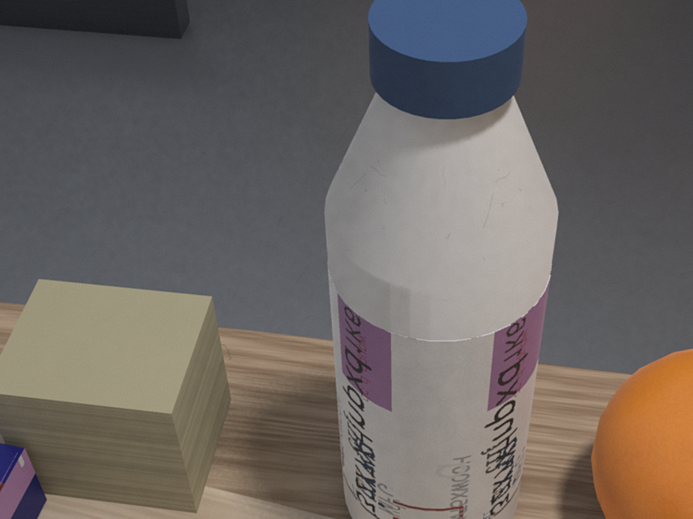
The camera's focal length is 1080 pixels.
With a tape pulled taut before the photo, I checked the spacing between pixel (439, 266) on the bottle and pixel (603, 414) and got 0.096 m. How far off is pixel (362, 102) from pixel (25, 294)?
0.62 m
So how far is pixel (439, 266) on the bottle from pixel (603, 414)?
0.096 m
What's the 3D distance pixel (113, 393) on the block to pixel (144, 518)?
0.049 m
